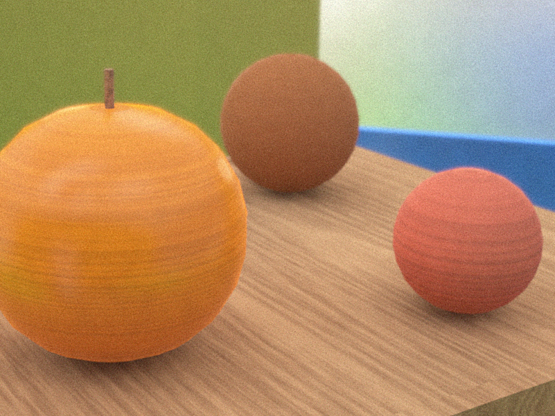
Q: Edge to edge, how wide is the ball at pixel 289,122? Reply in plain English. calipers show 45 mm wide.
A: The width of the ball at pixel 289,122 is 45 mm.
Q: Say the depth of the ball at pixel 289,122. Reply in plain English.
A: Relative to the camera, the ball at pixel 289,122 sits at a depth of 318 mm.
